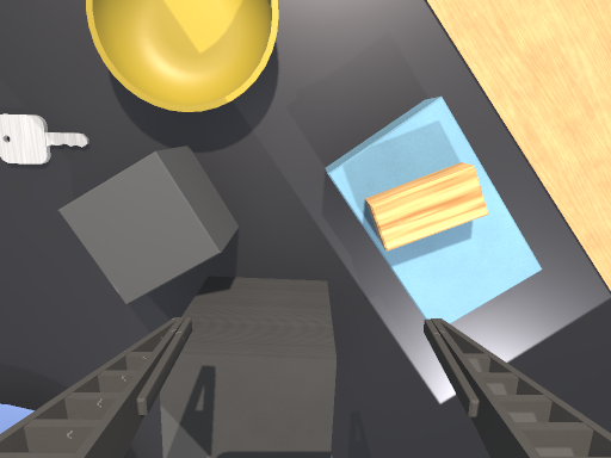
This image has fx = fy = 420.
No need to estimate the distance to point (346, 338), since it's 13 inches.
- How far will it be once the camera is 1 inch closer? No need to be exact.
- 12 inches
